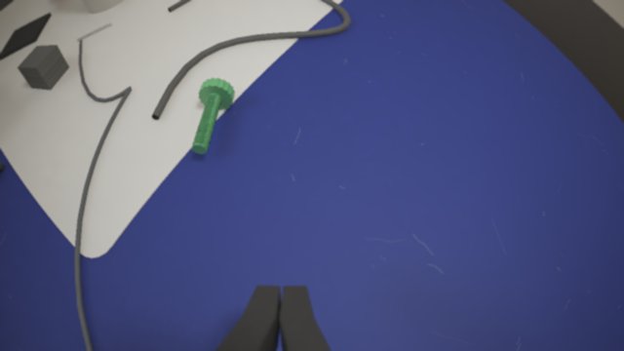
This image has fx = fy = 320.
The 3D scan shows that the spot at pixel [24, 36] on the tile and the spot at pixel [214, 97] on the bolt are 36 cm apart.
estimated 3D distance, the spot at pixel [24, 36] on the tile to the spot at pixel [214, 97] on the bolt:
36 cm.
